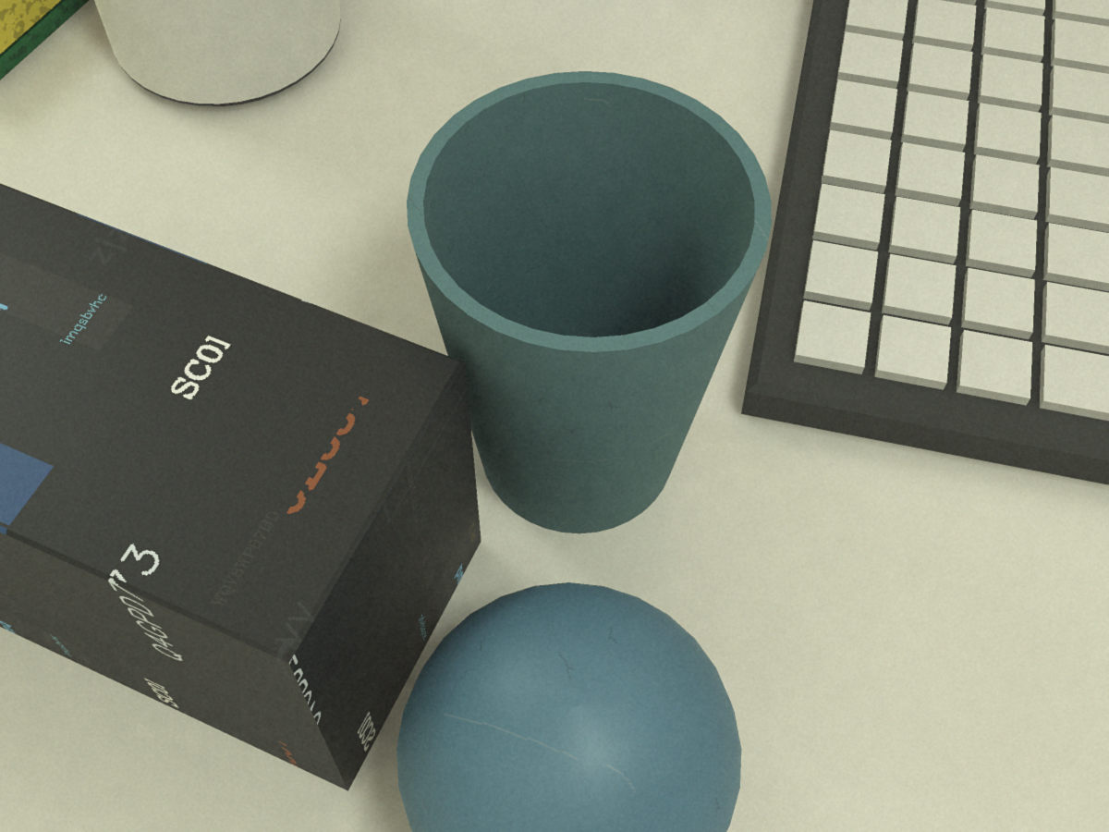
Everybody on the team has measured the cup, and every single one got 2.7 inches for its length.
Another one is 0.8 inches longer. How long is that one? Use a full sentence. It works out to 3.5 inches.
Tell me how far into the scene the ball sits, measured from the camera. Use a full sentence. Measured from the camera, the ball is 6.3 inches away.
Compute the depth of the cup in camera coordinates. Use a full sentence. The depth of the cup is 8.6 inches.
